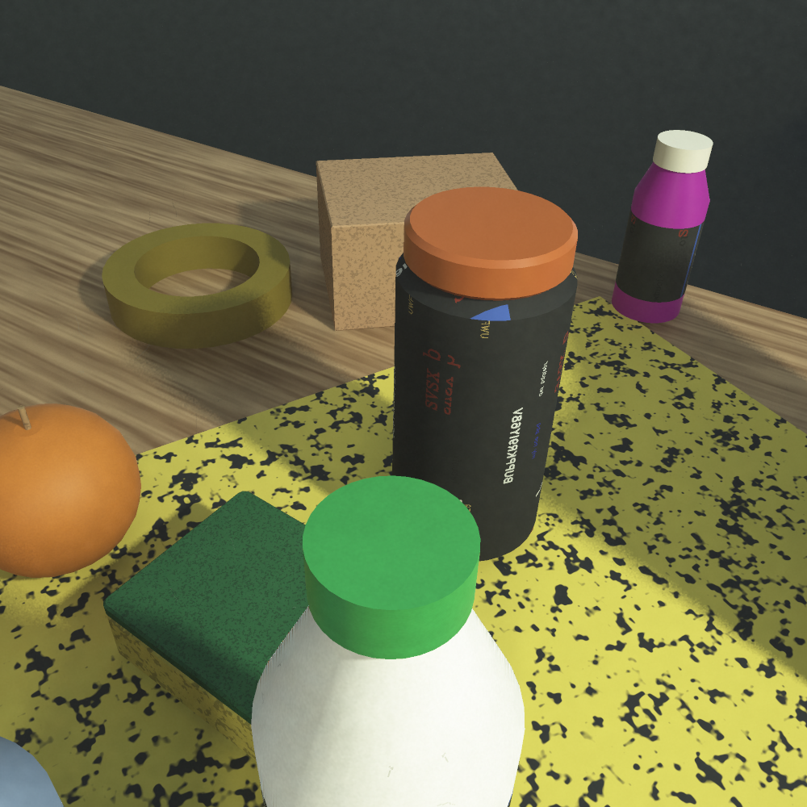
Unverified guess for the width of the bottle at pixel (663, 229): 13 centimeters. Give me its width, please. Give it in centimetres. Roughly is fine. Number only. 4
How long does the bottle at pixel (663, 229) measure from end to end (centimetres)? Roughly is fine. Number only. 11
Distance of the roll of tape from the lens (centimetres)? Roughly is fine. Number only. 46
